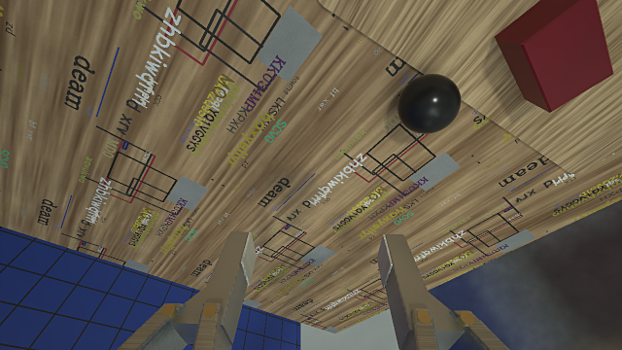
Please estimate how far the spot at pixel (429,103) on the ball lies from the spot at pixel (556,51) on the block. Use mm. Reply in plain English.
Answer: Straight line: 68mm.
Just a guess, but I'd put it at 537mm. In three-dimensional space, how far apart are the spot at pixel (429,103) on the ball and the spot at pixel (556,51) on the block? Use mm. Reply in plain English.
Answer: Around 68mm, point to point.
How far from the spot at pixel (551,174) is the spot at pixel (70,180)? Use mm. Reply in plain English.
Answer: Around 409mm.
